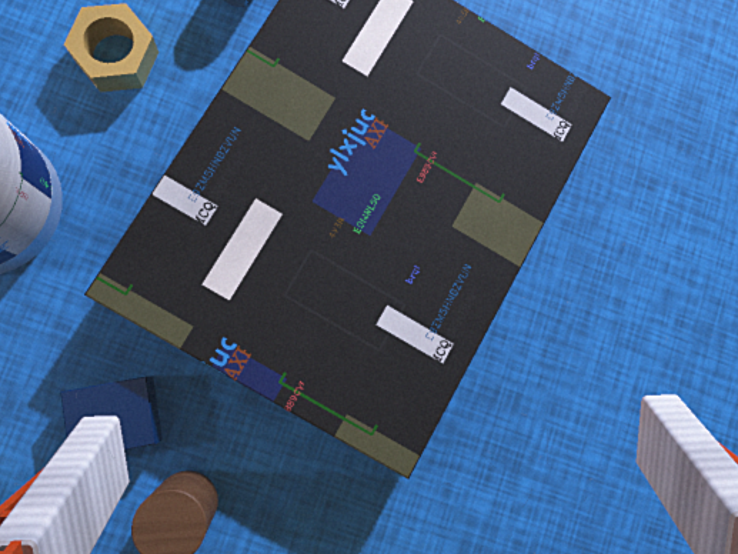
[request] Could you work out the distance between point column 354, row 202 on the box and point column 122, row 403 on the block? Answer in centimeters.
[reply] Approximately 12.6 cm.
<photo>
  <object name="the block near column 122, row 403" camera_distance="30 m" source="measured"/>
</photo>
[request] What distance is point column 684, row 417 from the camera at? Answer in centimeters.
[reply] Approximately 13 cm.
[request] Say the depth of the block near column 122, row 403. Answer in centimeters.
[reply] It looks closer to 29.5 cm, so I'd double-check that 30 m.
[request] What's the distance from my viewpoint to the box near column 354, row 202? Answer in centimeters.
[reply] Approximately 30.1 cm.
